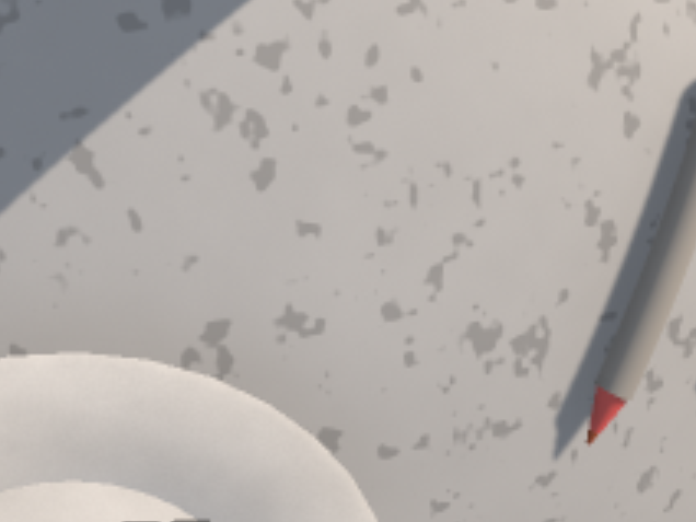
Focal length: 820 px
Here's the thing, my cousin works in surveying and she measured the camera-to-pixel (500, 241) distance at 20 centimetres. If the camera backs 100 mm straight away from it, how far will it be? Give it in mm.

300 mm.

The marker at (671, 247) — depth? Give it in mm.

About 206 mm.

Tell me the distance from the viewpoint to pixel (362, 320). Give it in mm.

About 193 mm.

